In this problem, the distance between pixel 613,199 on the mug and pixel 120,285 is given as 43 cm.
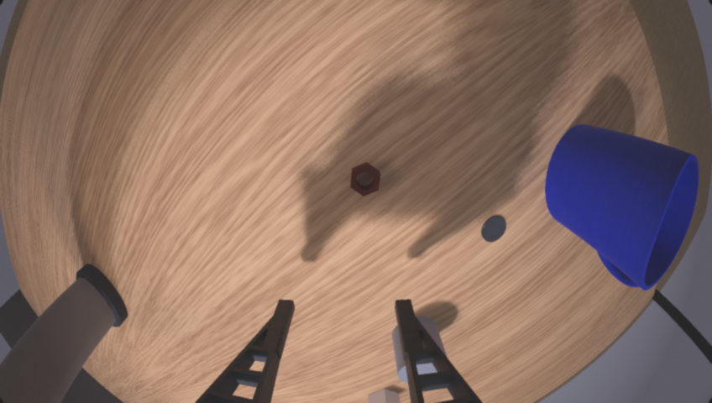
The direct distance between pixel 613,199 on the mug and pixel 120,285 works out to 43 cm.
